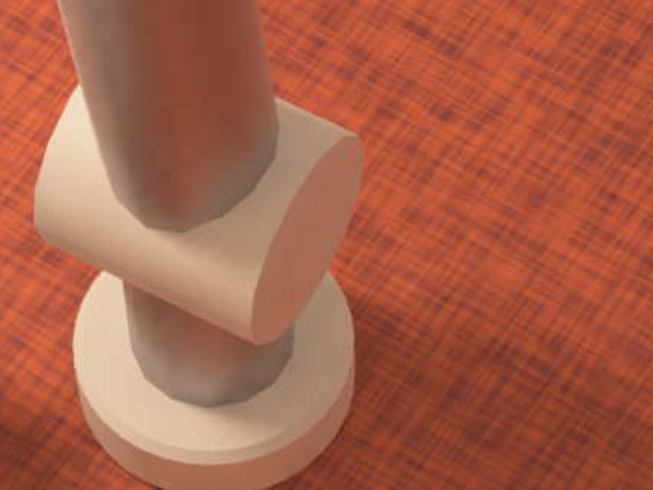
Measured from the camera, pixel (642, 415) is 1.415 m away.
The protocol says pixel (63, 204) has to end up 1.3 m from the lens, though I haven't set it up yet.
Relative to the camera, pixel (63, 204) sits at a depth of 1.282 m.
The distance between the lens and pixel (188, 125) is 1.195 m.
